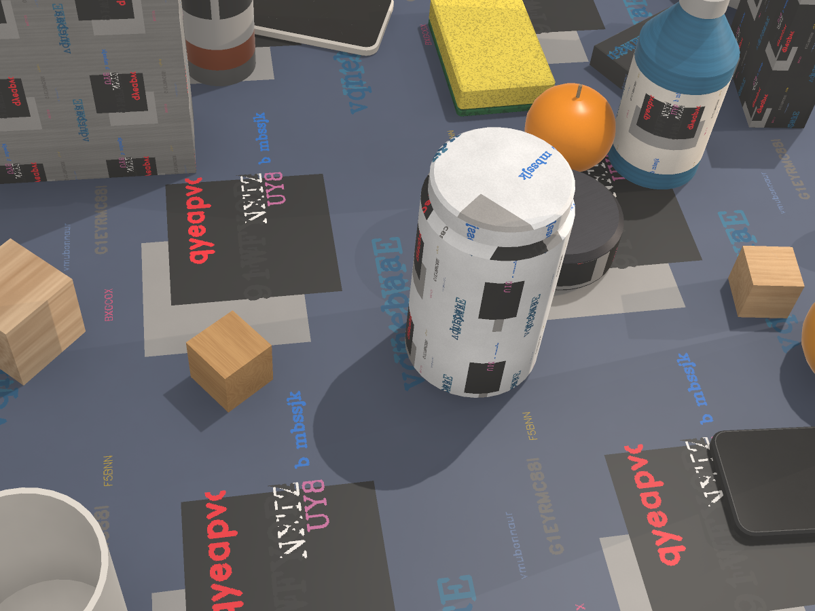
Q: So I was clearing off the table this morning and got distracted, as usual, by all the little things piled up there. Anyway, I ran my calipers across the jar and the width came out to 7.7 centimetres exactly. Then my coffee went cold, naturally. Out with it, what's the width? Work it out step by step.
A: Actual span = 7.7 cm (given)
Answer: 7.7 cm
